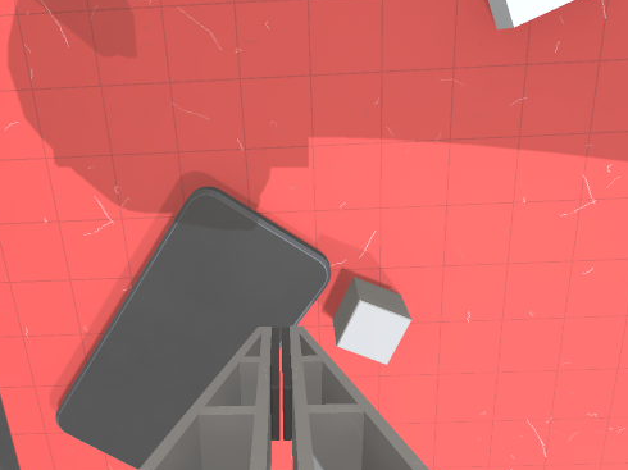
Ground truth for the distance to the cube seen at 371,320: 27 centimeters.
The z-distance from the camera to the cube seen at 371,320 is 27 centimeters.
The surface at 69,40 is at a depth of 24.5 centimeters.
